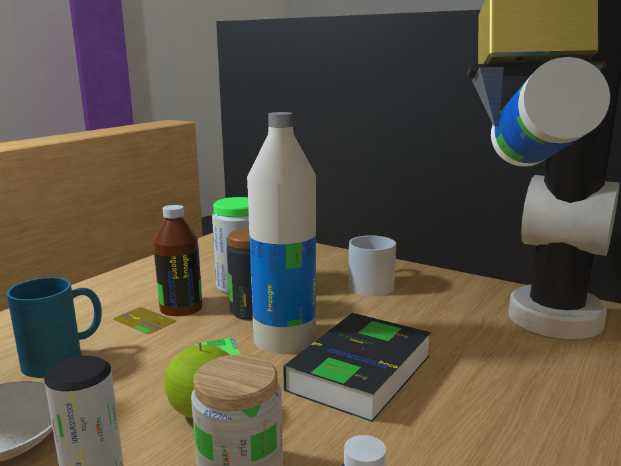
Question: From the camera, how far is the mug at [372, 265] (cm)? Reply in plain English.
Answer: 94.8 centimetres, roughly.

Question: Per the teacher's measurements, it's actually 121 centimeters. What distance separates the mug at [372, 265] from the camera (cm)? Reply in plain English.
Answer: Using the given value, 121 centimetres.

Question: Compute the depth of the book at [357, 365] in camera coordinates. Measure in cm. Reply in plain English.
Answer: 87.2 centimetres from the camera.

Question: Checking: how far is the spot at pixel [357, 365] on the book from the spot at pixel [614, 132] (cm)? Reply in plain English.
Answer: 68.2 centimetres

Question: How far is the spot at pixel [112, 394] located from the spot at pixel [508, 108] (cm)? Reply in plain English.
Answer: It comes to 51 centimetres.

